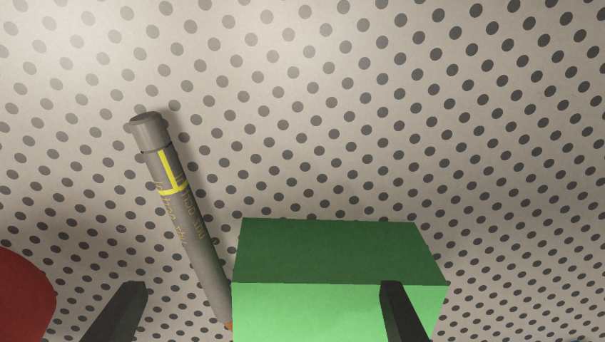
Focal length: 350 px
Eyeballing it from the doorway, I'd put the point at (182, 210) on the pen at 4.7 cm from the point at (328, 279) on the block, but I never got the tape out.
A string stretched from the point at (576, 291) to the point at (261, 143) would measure 16.8 cm.
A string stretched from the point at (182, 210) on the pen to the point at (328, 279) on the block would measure 5.7 cm.
